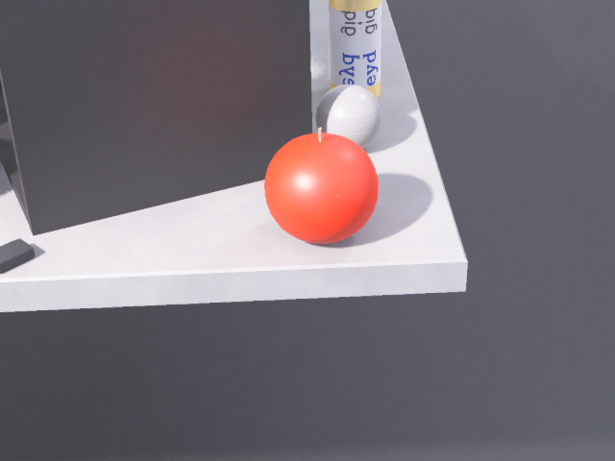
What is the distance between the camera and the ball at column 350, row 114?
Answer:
84.7cm
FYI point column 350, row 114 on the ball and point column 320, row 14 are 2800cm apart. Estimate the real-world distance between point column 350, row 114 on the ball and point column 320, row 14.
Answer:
I think there's been a mix-up: it looks like 35.1cm, not 2800cm.
